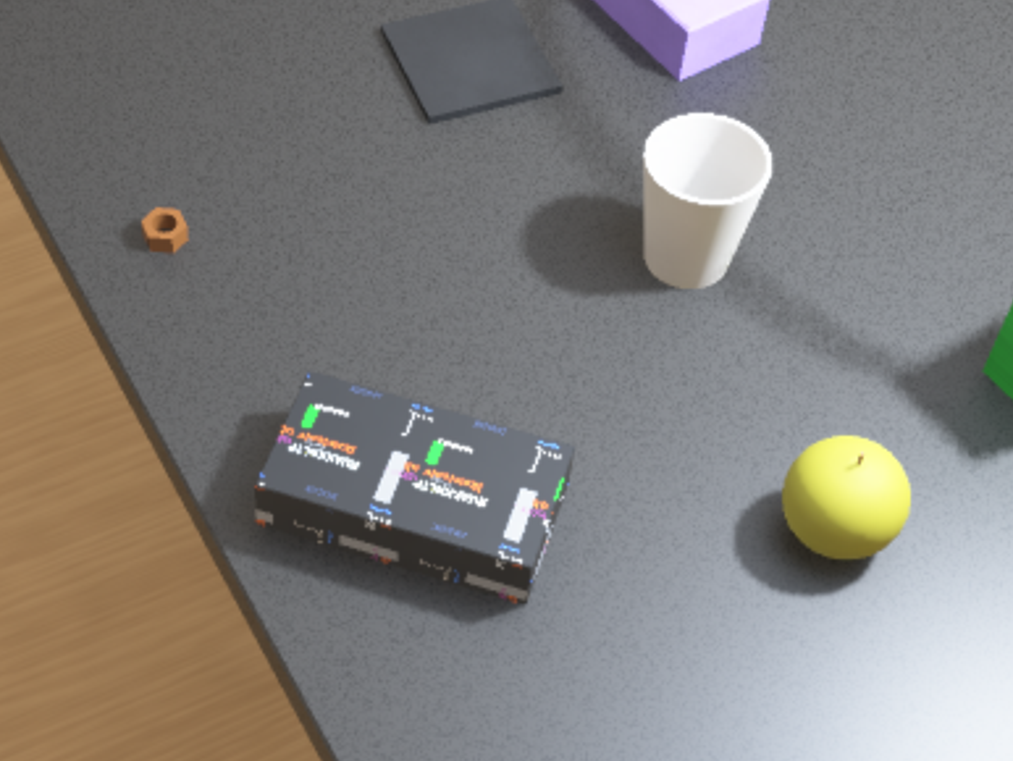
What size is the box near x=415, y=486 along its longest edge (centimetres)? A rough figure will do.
16 cm.

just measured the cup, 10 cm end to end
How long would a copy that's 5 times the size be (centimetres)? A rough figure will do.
50 cm.

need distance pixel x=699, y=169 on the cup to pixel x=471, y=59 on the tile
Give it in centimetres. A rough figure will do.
20 cm.

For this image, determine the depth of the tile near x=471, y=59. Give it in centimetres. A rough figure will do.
129 cm.

